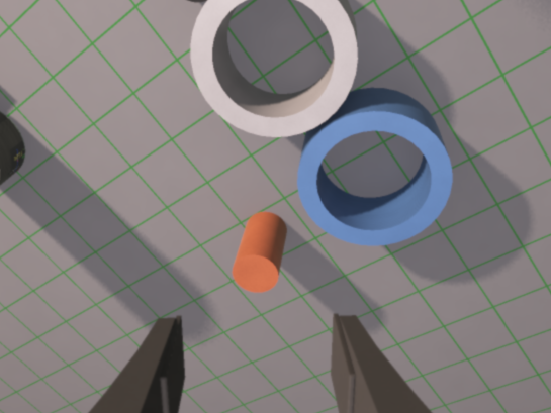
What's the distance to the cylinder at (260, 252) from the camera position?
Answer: 39.3 cm.
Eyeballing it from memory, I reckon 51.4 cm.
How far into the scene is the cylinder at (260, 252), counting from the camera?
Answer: 39.3 cm.
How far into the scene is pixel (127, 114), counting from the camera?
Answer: 41.4 cm.
